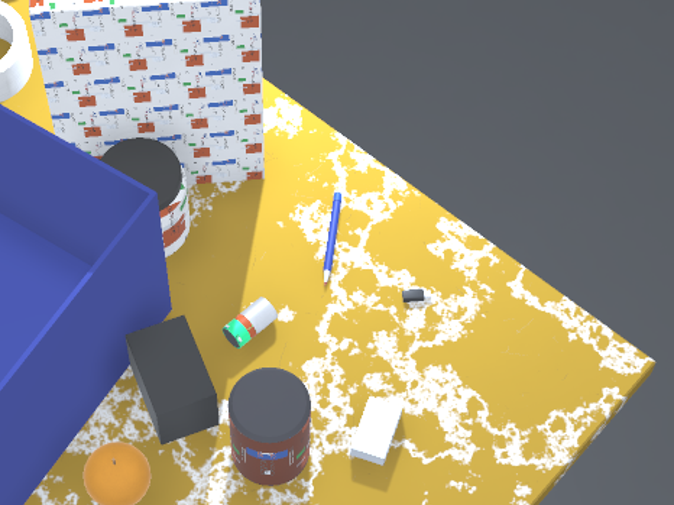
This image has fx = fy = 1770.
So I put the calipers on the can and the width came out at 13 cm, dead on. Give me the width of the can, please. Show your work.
True span: about 13.0 cm (given)
So the width is 13.0 cm.
